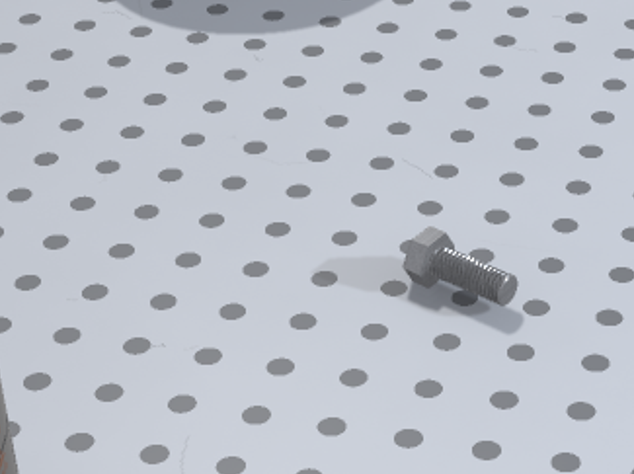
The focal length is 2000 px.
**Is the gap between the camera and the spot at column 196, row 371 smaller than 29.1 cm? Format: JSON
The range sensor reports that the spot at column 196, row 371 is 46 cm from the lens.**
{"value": false}

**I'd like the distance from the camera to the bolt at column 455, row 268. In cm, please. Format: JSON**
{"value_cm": 47.3}

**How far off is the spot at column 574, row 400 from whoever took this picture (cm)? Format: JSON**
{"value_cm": 44.4}

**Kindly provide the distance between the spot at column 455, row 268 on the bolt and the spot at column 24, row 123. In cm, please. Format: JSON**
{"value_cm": 14.3}

